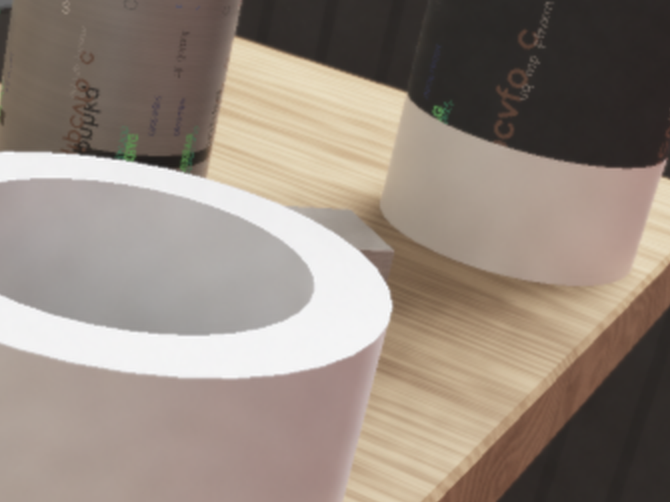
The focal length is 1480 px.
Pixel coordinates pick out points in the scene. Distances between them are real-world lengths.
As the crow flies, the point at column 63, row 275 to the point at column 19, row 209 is 21 millimeters.
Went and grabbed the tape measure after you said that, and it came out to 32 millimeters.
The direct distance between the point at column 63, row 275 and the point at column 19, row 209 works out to 32 millimeters.
